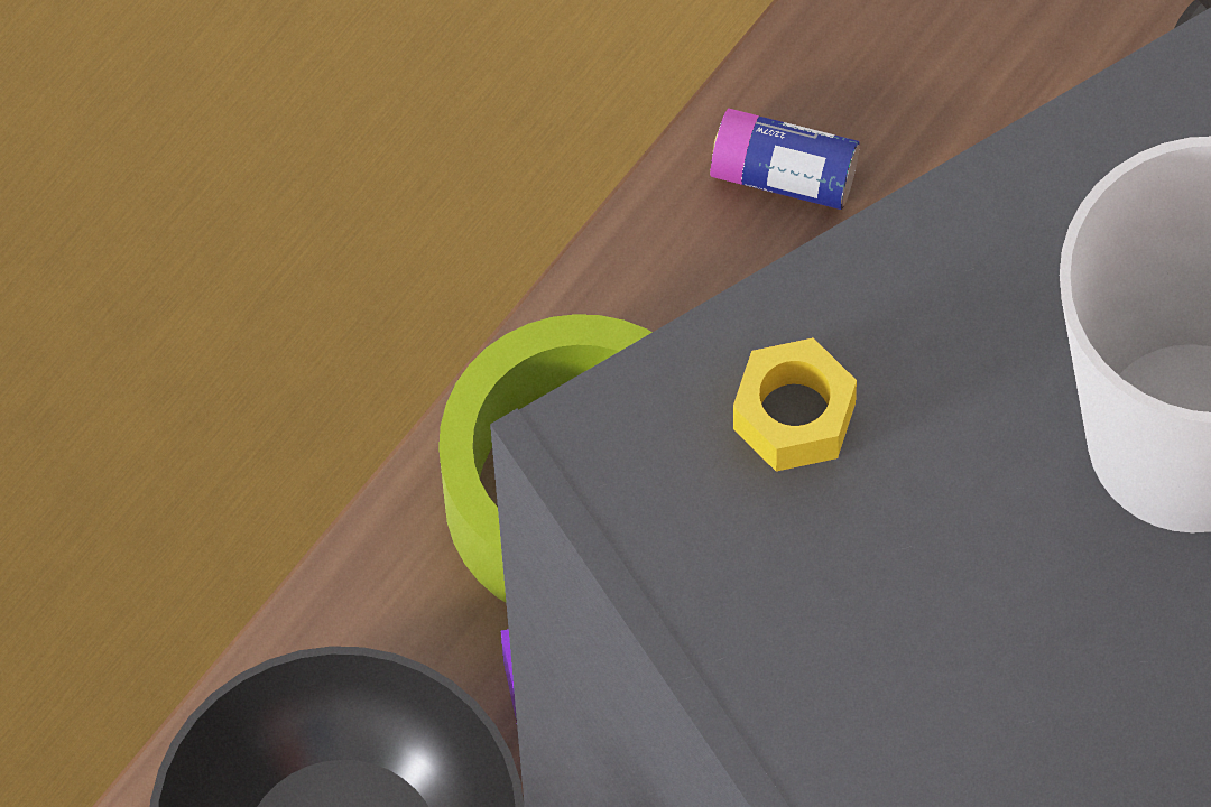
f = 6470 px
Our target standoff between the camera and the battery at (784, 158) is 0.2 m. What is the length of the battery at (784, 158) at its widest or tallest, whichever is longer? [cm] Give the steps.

Distance from the camera ≈ 235.7 cm
Opposite edges: (714, 141), (853, 176)
Size in the image = √((853 − 714)² + (176 − 141)²) = 143 px
Physical size = distance from the camera × size in the image ÷ focal length = 235.7 × 143 ÷ 6470 = 5.2 cm
